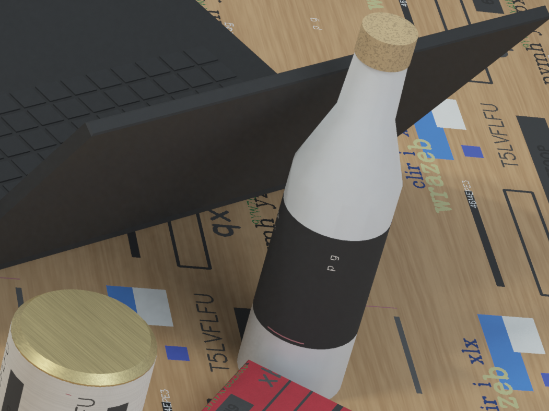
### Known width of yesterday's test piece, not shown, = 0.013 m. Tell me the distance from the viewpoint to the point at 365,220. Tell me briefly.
Somewhere near 1.68 m.

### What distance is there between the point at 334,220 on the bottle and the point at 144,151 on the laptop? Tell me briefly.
Straight line: 0.11 m.

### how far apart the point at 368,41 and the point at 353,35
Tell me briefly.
Estimated: 0.44 m.

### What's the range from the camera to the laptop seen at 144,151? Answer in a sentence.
The depth is 1.68 m.

